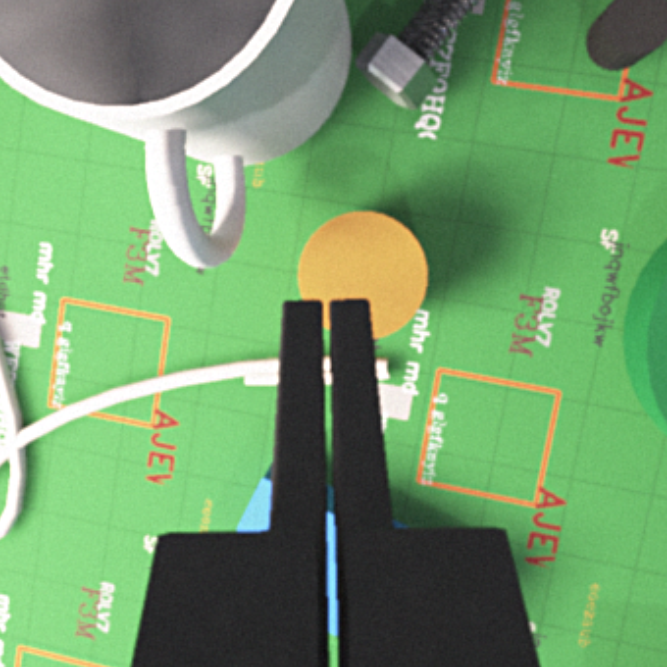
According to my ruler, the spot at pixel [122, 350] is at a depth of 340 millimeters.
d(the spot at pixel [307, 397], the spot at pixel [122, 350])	248 millimeters
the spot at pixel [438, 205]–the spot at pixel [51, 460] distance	240 millimeters
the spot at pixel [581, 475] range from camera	327 millimeters
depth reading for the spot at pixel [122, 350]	340 millimeters
